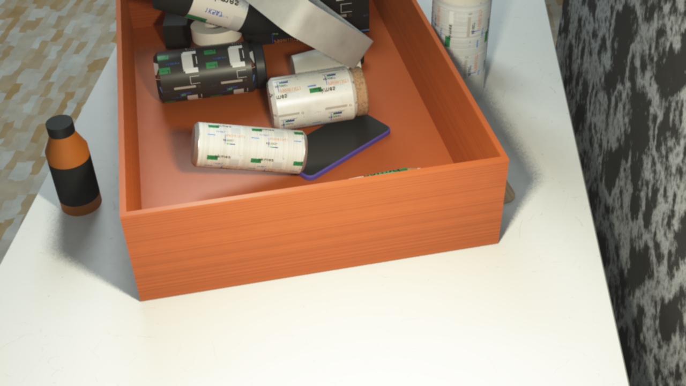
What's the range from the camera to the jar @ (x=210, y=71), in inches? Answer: 46
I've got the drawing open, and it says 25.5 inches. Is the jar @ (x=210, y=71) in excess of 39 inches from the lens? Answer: no
